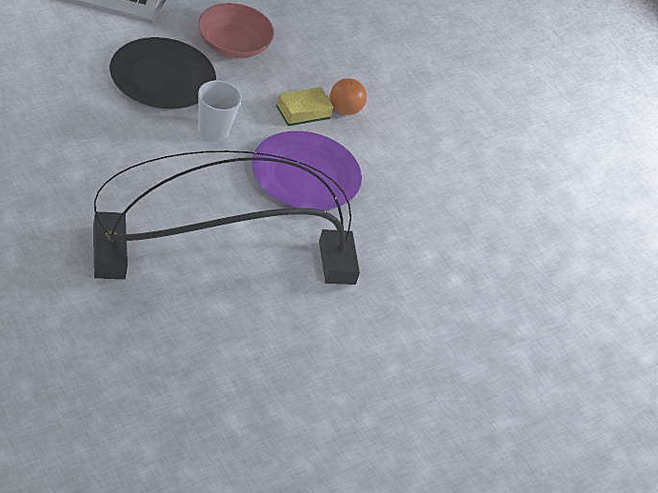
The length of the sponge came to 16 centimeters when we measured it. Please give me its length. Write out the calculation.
True span = 16.0 cm (as stated)
No estimate is needed, so the answer is 16.0 cm.
